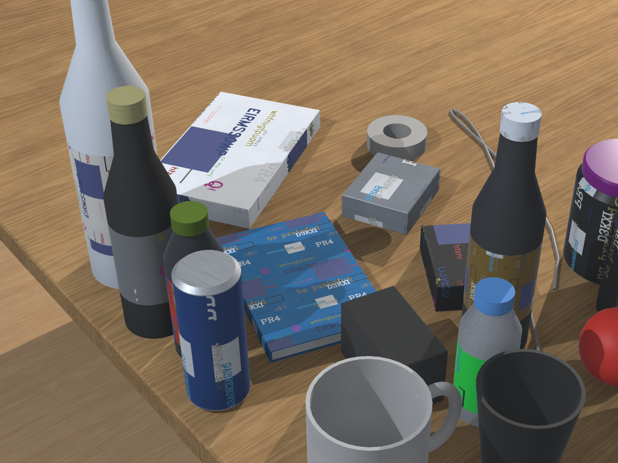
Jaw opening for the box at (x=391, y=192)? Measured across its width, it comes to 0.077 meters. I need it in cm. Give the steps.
True size = 7.7 cm (given)
No estimate is needed, so the answer is 7.7 cm.
